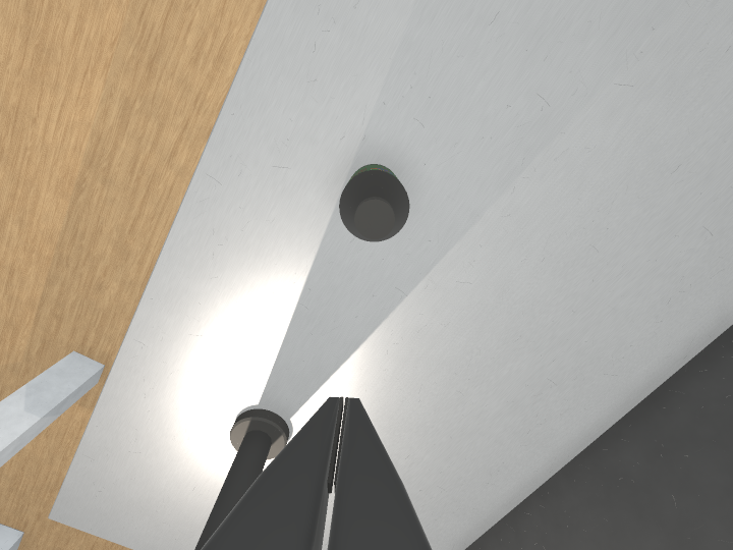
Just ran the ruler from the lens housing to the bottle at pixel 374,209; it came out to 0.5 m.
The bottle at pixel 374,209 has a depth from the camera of 0.5 m.
